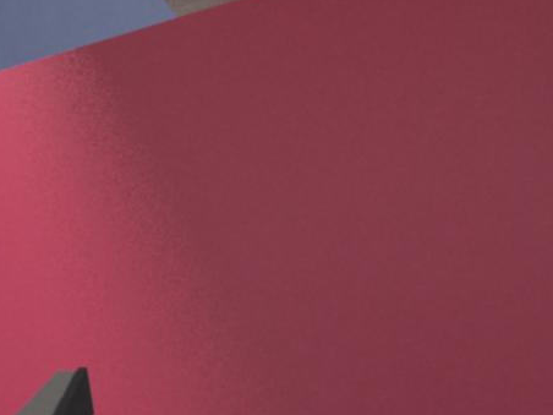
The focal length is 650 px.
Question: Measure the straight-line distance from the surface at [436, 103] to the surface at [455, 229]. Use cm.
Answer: 6 centimetres

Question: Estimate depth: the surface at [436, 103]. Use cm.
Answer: 29.9 centimetres

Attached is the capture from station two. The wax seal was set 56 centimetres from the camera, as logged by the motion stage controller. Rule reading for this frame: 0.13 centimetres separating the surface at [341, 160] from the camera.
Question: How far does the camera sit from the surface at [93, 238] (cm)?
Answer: 32.8 centimetres

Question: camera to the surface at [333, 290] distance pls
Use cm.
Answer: 29.5 centimetres

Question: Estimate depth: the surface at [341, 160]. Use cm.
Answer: About 30.5 centimetres, going by the photo. Is 0.13 centimetres a typo?

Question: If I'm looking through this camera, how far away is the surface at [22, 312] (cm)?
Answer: 33 centimetres

